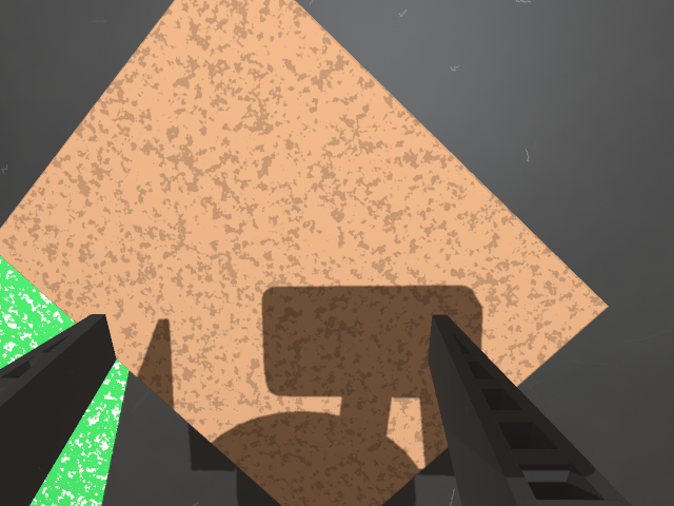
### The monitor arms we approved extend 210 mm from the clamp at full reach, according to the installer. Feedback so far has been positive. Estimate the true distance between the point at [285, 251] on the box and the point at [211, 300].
32 mm

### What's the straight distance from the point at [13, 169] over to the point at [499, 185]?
262 mm

